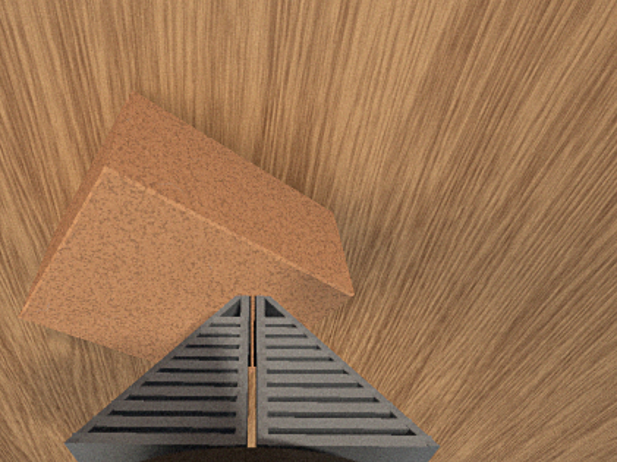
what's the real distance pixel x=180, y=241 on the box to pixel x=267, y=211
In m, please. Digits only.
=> 0.033
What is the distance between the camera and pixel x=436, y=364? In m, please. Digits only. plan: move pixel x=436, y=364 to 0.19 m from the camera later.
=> 0.27
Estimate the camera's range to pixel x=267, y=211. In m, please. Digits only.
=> 0.145
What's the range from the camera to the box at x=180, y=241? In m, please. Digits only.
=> 0.123
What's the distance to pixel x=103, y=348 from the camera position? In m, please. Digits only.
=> 0.223
